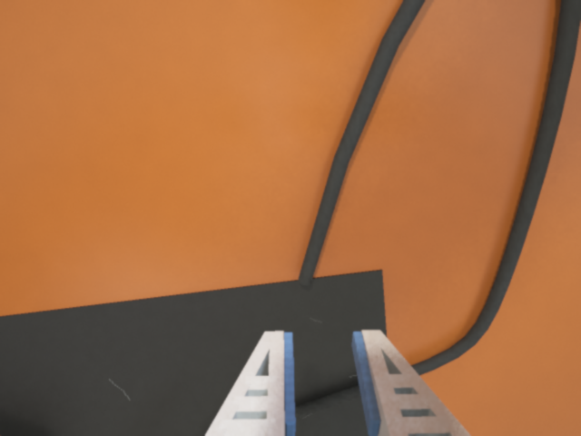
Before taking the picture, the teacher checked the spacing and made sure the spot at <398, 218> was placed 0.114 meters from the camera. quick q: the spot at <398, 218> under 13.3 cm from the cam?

Yes.

